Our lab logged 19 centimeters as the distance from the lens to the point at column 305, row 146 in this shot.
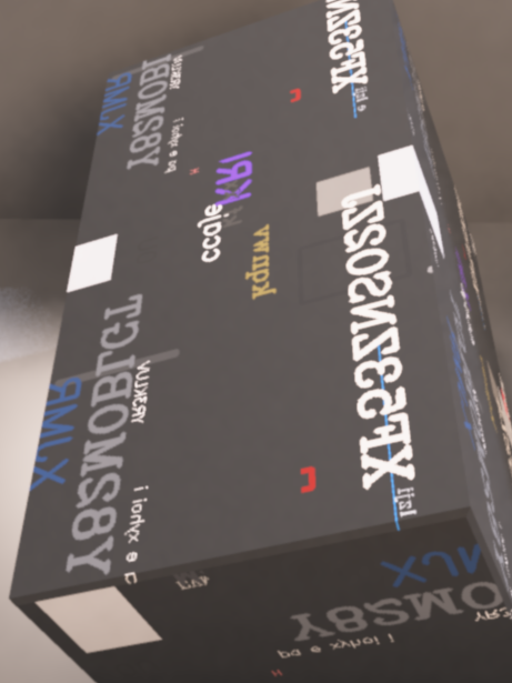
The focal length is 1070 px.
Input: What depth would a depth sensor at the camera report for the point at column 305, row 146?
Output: 19 centimeters
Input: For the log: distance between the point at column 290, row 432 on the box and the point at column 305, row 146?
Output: 6.3 centimeters
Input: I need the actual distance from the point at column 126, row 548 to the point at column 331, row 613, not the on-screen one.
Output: 2.9 centimeters
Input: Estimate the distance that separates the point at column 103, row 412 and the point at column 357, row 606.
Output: 4.8 centimeters
